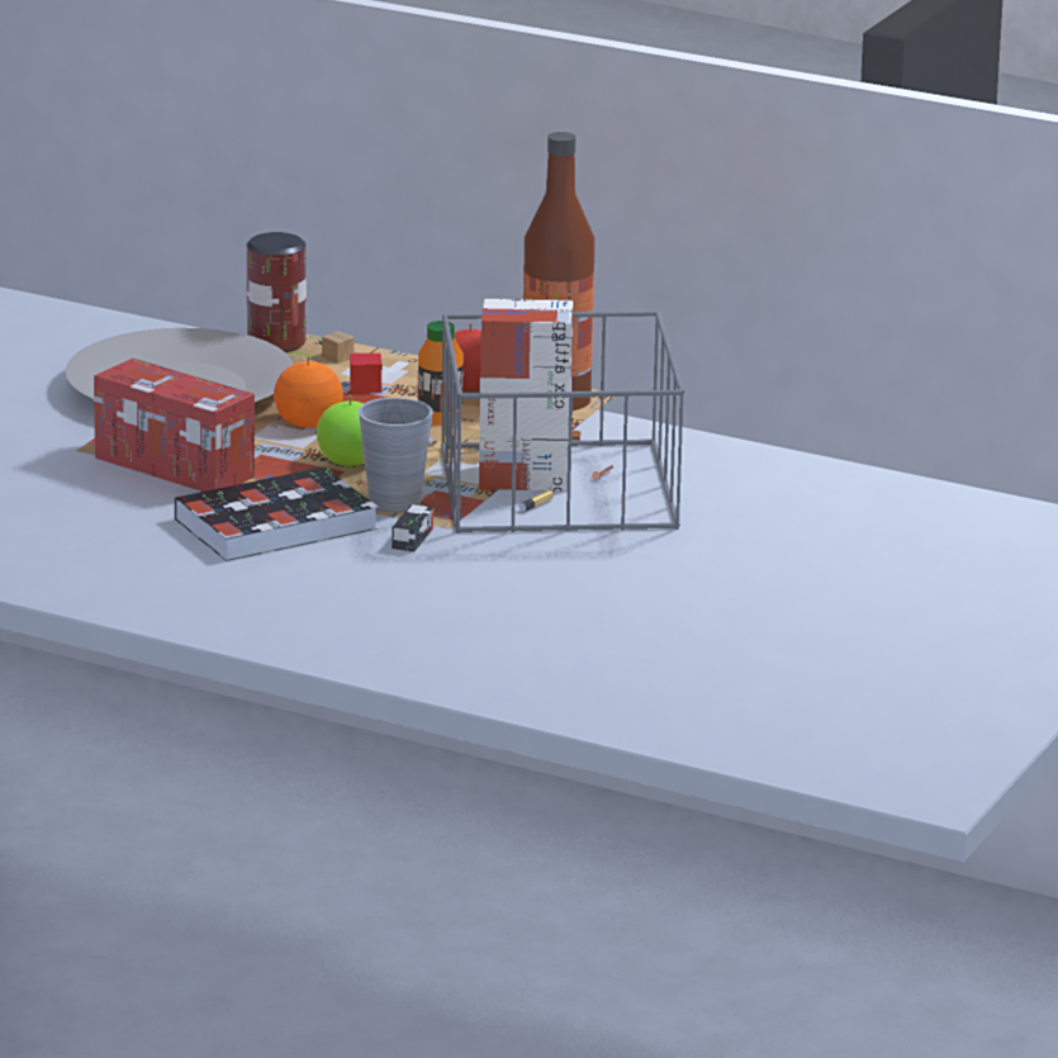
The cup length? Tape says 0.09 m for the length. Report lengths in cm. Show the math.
Actual size = 9.0 cm, as given
Answer: 9.0 cm
